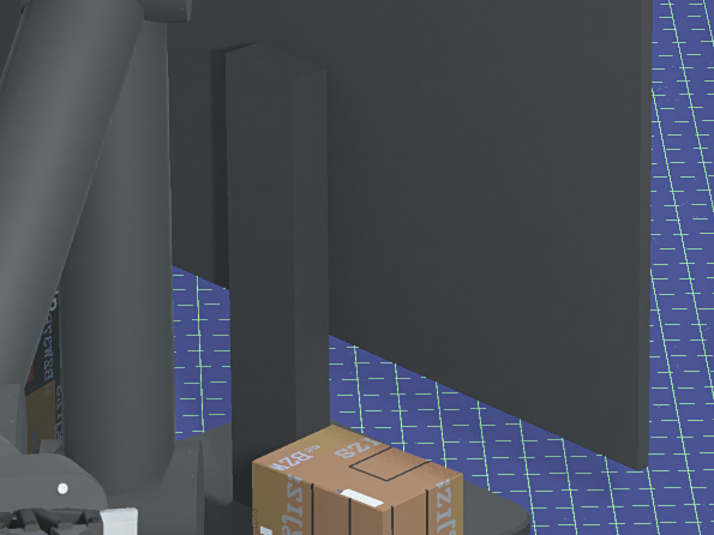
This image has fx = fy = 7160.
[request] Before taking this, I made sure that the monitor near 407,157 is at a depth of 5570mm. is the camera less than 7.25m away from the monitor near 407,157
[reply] Yes
